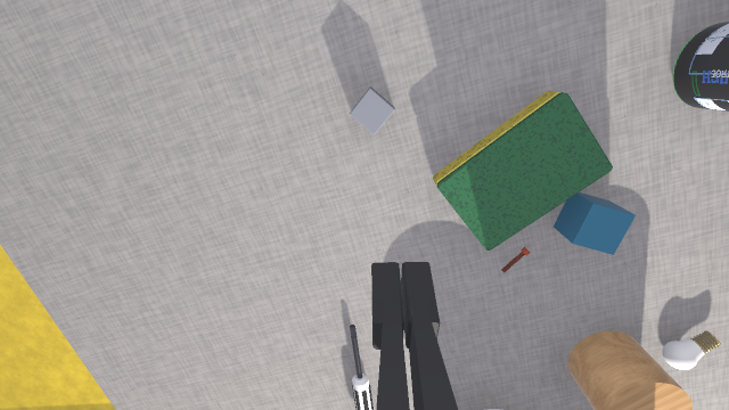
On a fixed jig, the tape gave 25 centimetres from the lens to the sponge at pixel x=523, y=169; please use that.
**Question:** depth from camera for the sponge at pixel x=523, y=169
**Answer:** 25 centimetres

